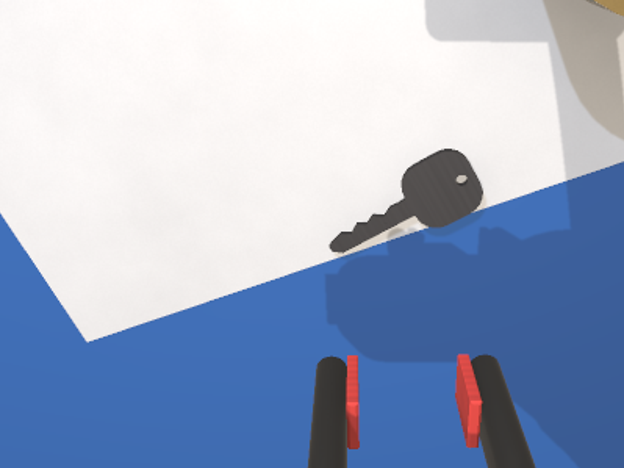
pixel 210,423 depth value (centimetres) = 28.4
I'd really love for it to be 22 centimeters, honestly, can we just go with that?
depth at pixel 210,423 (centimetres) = 28.4
